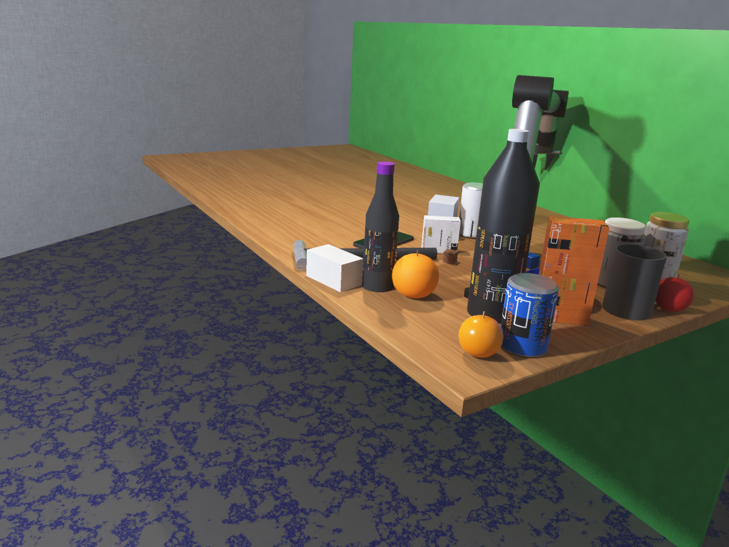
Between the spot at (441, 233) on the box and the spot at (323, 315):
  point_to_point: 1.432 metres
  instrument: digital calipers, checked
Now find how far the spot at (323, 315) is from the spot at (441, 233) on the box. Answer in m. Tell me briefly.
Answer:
1.432 metres
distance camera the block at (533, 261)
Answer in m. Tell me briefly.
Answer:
Depth: 1.235 metres.
